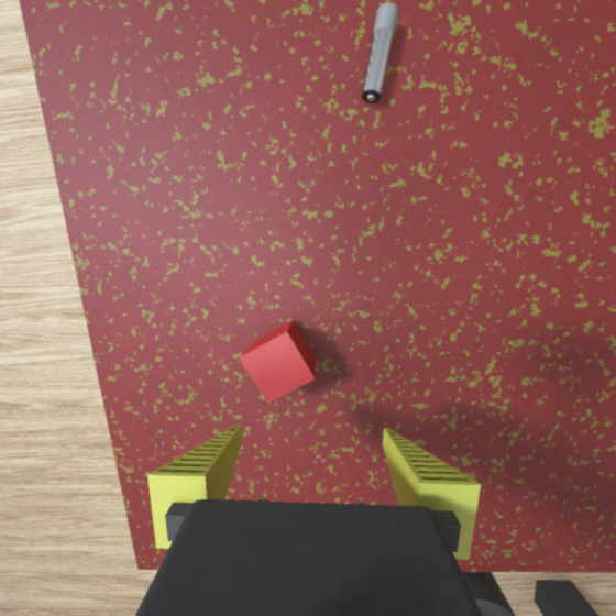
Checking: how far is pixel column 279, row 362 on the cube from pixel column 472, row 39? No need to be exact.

0.26 meters

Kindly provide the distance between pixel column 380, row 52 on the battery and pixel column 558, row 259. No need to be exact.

0.2 meters

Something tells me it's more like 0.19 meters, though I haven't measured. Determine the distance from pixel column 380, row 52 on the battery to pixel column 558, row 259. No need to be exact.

0.2 meters

